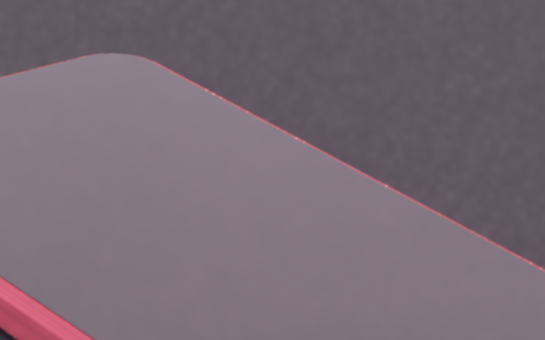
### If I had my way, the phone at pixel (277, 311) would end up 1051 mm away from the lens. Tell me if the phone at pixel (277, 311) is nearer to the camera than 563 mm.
yes

